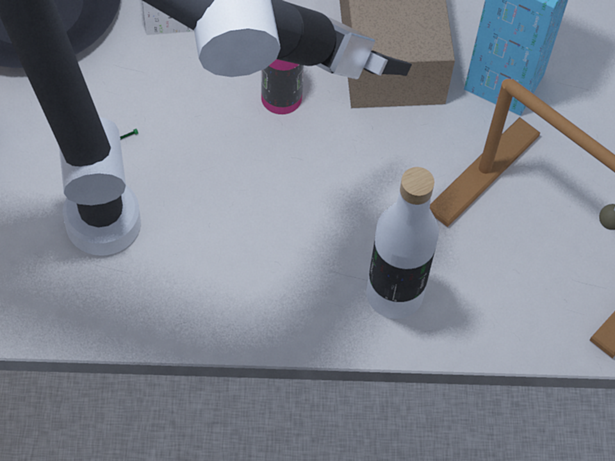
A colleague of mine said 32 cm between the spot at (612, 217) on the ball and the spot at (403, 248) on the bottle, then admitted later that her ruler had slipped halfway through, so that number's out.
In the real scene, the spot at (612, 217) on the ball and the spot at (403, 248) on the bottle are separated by 23 cm, point to point.
